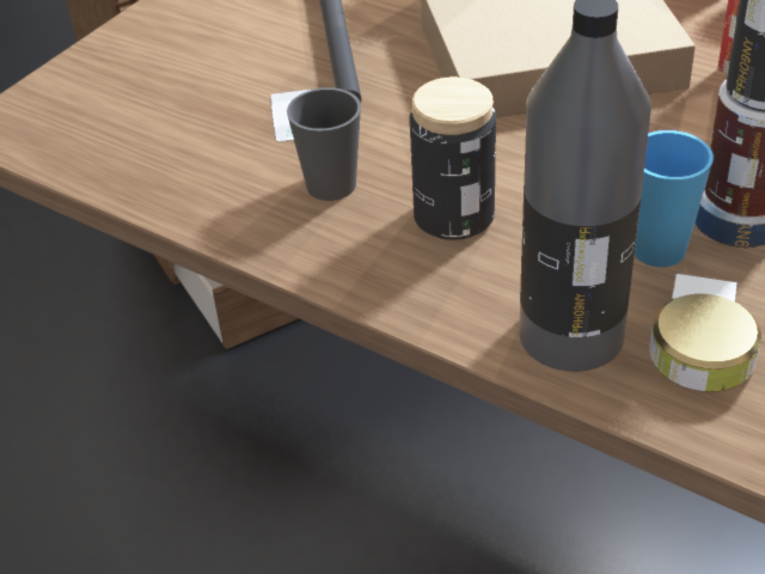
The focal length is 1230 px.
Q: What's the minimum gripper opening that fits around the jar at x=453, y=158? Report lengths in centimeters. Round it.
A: ~7 cm
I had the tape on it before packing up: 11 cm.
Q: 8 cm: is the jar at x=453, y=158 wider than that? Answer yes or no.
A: yes
